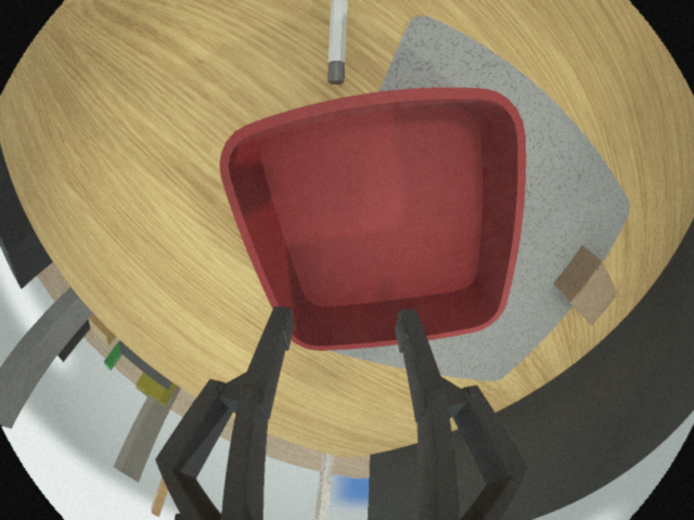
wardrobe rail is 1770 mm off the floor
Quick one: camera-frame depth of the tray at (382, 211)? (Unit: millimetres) 145 mm
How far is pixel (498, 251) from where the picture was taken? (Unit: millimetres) 123 mm
